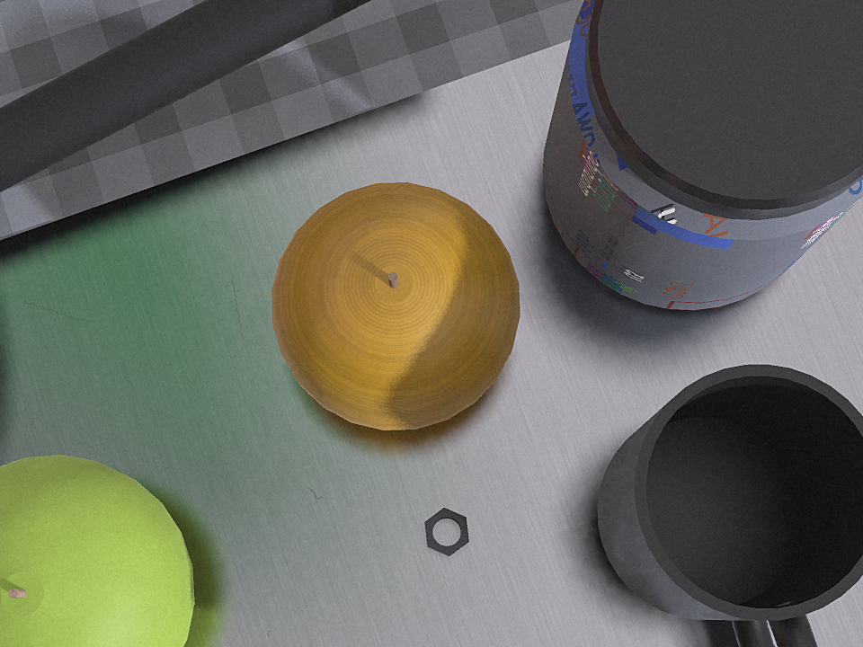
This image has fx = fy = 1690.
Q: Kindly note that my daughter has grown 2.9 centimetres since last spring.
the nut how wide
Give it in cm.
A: It's about 1.2 cm across.
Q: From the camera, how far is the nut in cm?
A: Approximately 51.7 cm.
